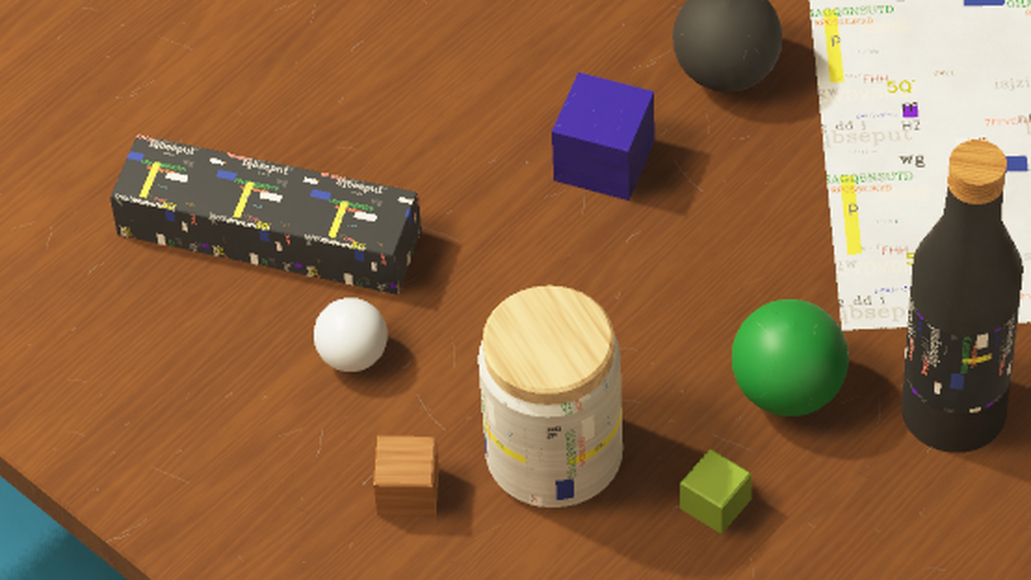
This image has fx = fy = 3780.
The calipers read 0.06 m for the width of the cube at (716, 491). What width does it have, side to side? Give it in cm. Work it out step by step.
Physical span = 6.0 cm (as stated)
So the width is 6.0 cm.
